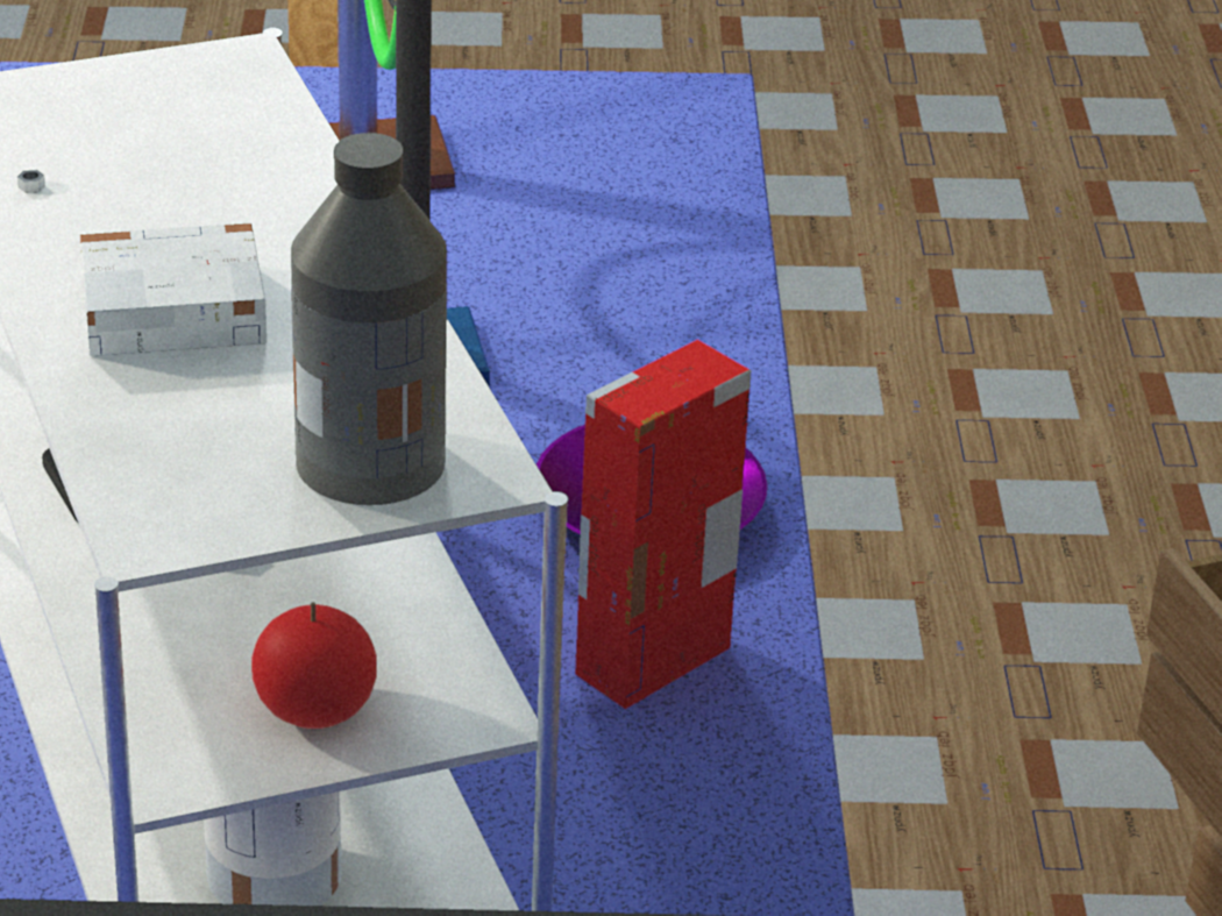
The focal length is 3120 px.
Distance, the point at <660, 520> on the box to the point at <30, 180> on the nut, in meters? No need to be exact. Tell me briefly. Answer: Around 0.4 m, point to point.
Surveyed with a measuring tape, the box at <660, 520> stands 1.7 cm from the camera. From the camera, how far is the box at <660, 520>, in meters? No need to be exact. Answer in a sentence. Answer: Roughly 1.7 m. The 1.7 cm figure must have the wrong number or unit.
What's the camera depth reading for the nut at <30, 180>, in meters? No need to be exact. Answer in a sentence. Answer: I'd estimate 1.6 m.
